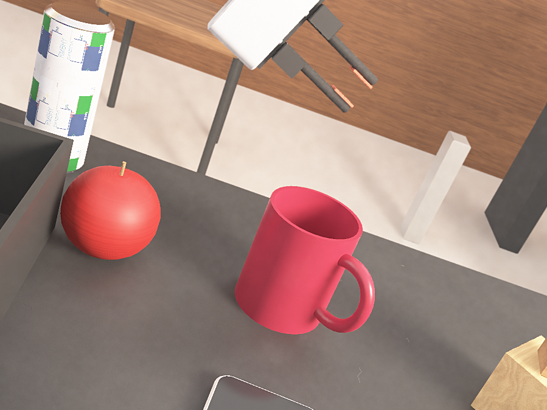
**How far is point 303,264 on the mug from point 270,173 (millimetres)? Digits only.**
1818

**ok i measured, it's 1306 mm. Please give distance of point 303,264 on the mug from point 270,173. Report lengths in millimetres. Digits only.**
1306

